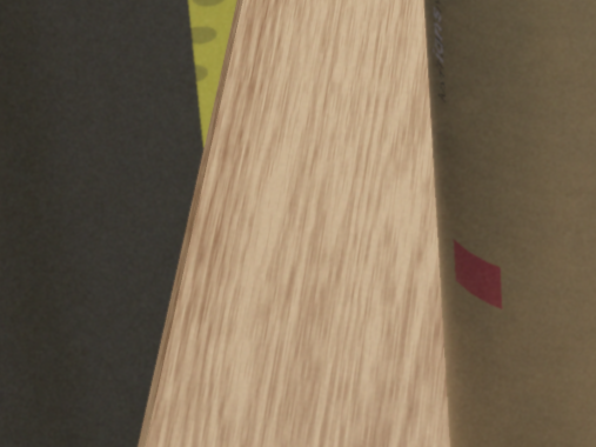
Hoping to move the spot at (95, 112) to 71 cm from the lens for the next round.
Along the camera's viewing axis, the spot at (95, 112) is 128 cm out.
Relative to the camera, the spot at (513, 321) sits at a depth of 57 cm.
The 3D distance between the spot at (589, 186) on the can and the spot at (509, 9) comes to 3 cm.
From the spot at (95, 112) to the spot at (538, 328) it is 72 cm.
